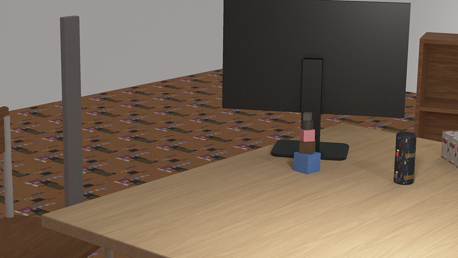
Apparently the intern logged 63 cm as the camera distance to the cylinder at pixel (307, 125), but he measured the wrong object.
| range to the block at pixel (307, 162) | 267 cm |
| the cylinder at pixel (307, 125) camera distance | 267 cm |
